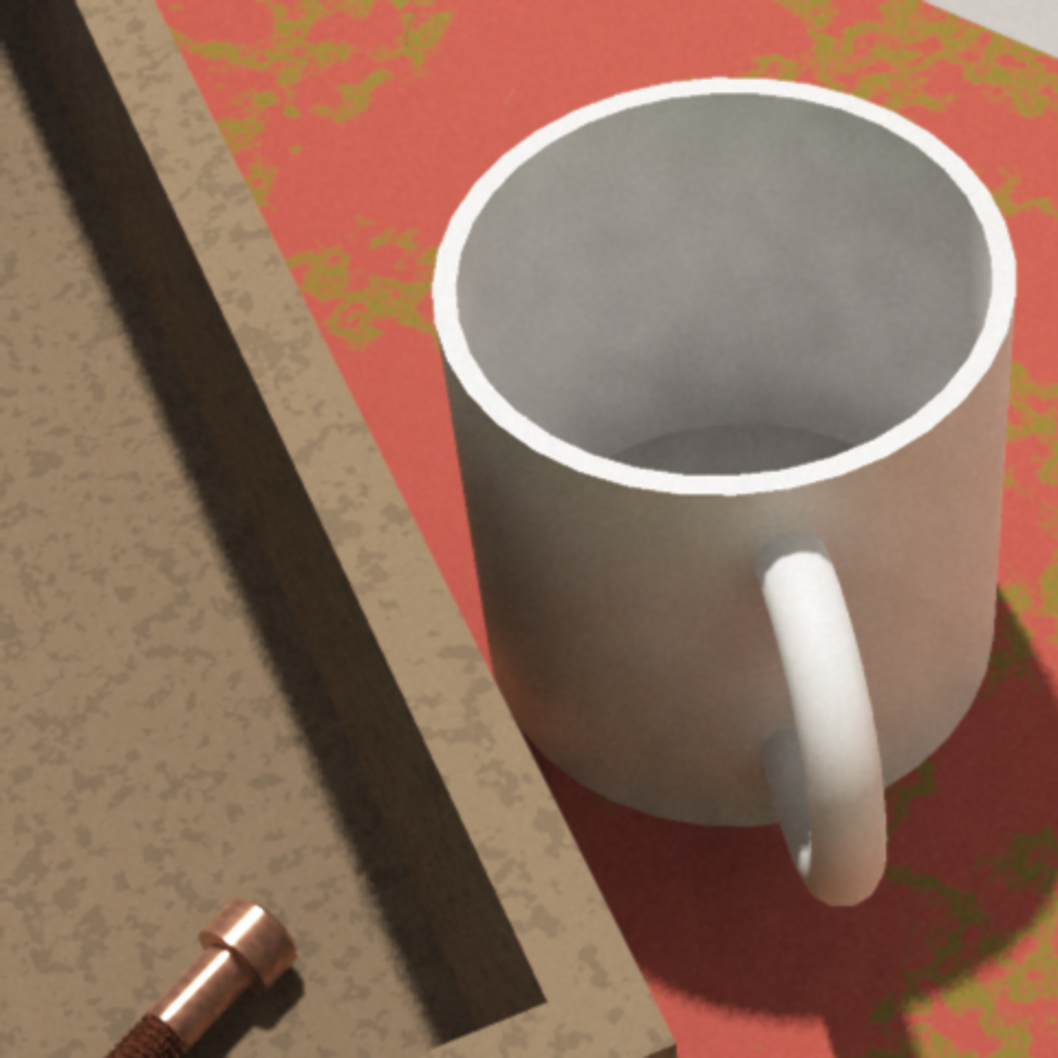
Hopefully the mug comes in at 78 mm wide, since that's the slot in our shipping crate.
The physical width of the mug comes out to 76 mm.
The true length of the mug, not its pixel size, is 108 mm.
